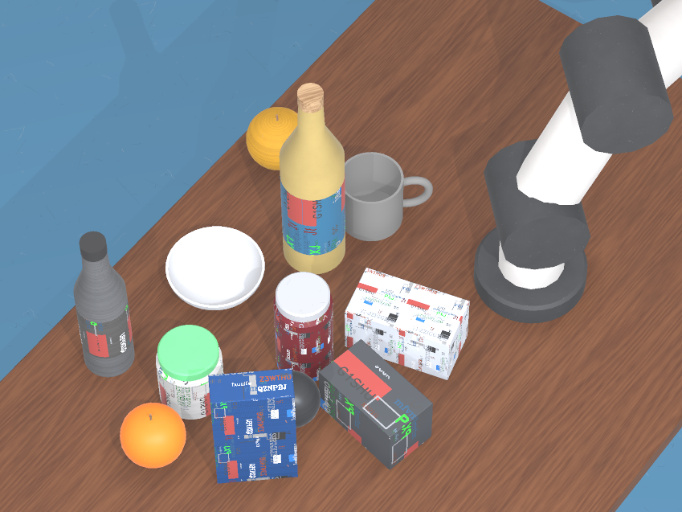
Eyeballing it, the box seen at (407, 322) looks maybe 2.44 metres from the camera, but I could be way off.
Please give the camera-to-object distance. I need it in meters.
2.94
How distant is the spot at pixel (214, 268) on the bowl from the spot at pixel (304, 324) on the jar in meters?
0.23
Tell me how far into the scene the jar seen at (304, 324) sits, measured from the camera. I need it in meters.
2.88
